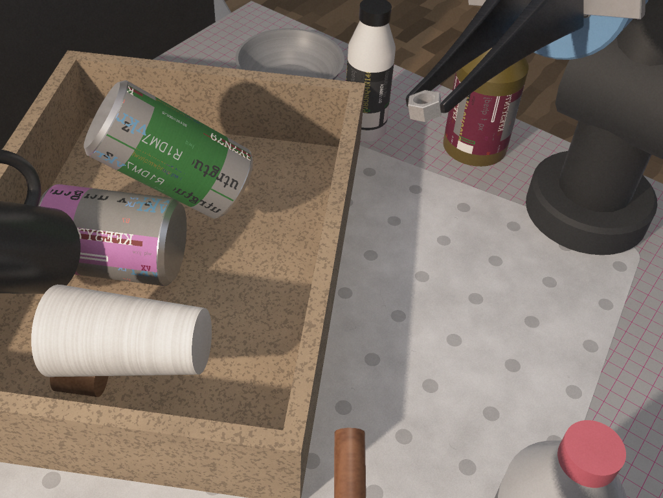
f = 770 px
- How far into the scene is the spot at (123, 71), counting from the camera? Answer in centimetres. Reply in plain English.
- The camera is 76.5 centimetres from the spot at (123, 71).
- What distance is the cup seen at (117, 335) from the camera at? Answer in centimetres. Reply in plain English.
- Roughly 51.5 centimetres from the viewpoint.
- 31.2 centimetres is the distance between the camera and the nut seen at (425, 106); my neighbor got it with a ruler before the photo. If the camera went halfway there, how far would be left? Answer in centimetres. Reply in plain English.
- Going by the figure you gave, it's 15.6 centimetres.
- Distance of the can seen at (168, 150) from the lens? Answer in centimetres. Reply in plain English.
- 59.5 centimetres from the camera.
